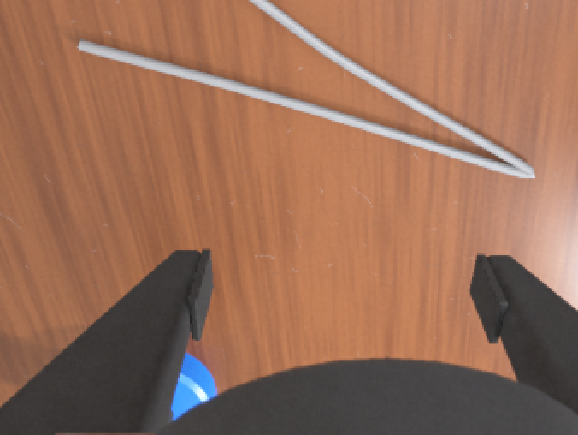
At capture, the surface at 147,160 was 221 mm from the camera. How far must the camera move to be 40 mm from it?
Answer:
It works out to 181 mm.
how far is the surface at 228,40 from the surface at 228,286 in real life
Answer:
I get 117 mm.
